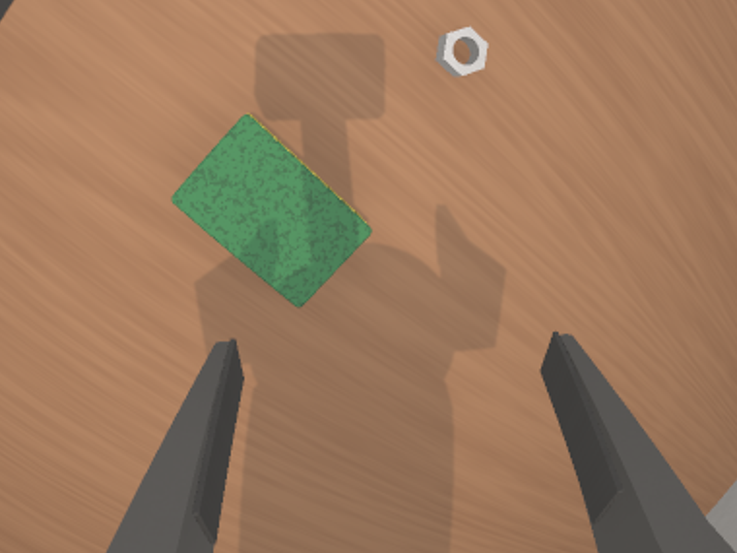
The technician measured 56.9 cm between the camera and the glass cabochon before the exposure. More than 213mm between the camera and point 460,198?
Yep
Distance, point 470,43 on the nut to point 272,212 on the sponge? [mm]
About 150mm
